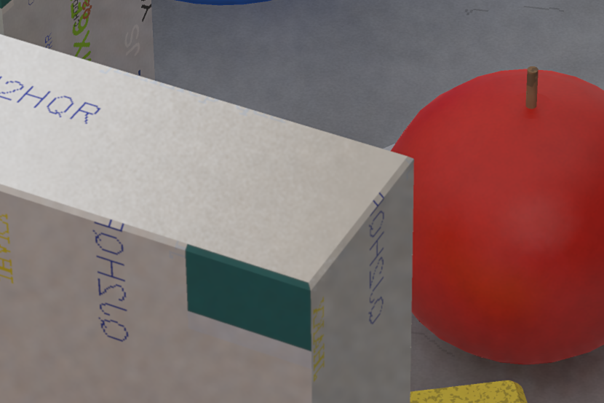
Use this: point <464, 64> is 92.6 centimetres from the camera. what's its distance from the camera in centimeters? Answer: 92.6
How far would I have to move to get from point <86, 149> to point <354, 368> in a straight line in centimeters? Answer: 6.3
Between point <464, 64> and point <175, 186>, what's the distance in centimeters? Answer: 37
